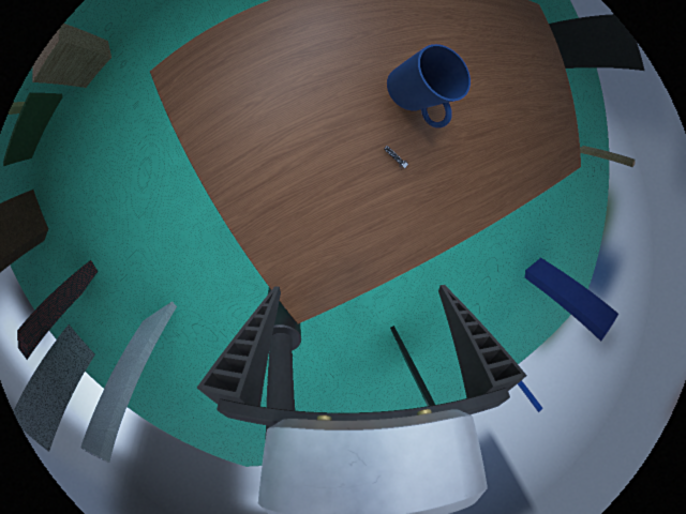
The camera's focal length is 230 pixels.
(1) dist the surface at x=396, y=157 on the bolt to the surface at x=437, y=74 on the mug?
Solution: Approximately 172 millimetres.
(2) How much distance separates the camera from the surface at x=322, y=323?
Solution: It's roughly 1638 millimetres from the lens.
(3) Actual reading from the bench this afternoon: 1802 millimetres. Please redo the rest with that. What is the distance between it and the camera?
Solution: 1802 millimetres, going by the figure you gave.
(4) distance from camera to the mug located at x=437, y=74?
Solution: The depth is 290 millimetres.
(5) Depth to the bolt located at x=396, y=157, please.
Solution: That's 383 millimetres.
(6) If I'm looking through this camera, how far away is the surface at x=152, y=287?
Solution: That's 1370 millimetres.
